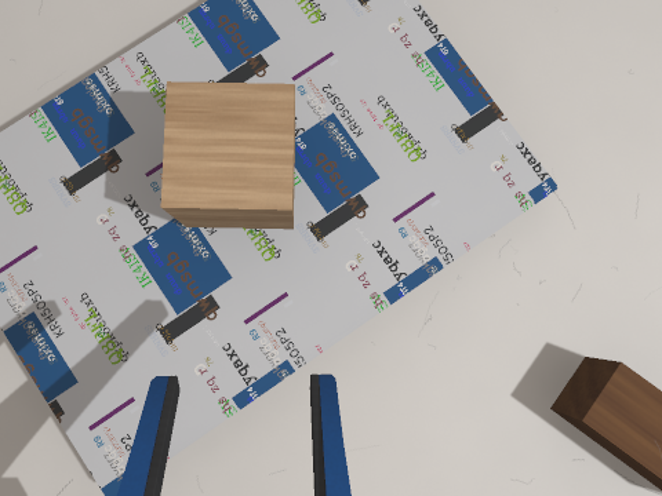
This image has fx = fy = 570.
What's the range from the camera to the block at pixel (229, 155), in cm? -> 16.4 centimetres
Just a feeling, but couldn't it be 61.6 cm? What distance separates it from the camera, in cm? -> 16.4 centimetres
